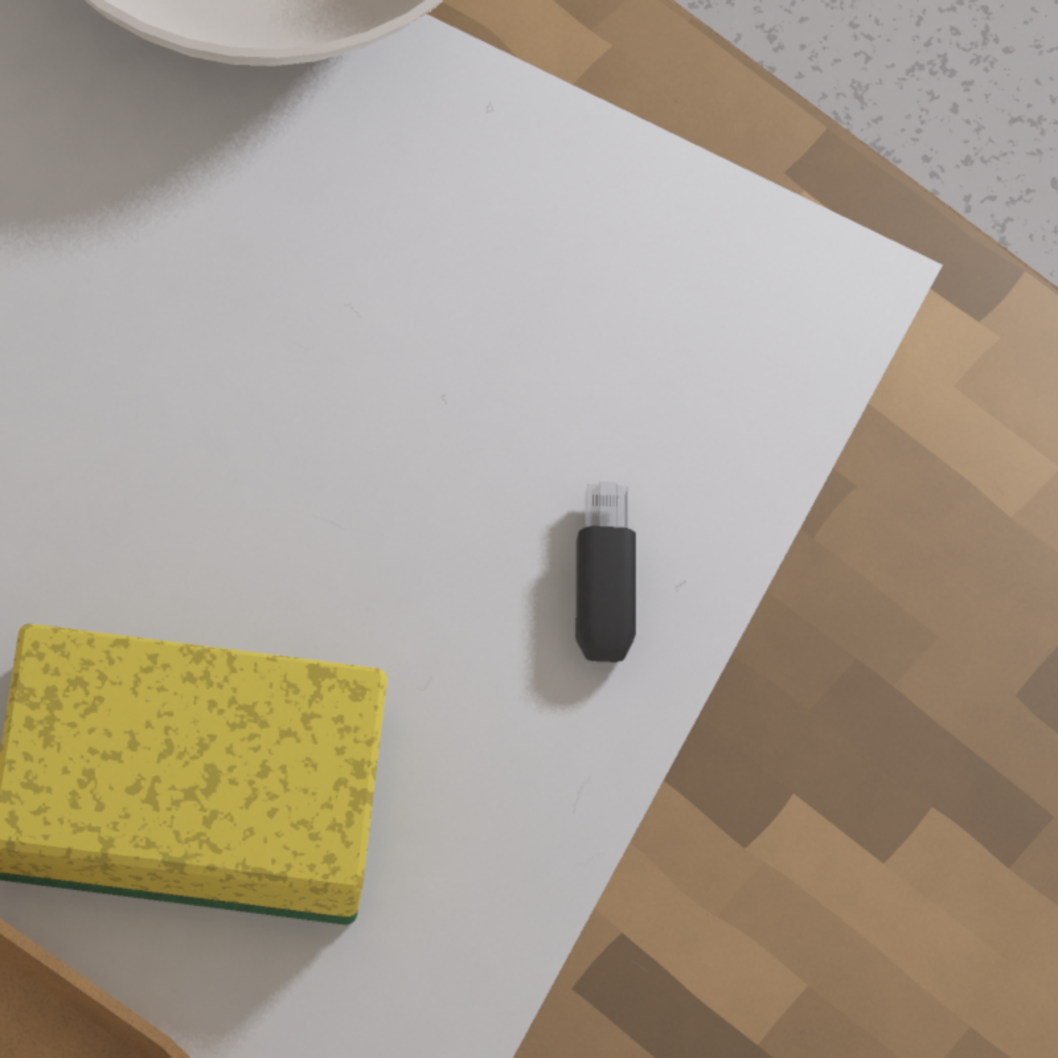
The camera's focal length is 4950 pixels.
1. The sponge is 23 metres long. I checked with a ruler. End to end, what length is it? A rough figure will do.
23 metres can't be right. It looks like about 0.1 metres.
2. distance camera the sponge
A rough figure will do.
1.4 metres
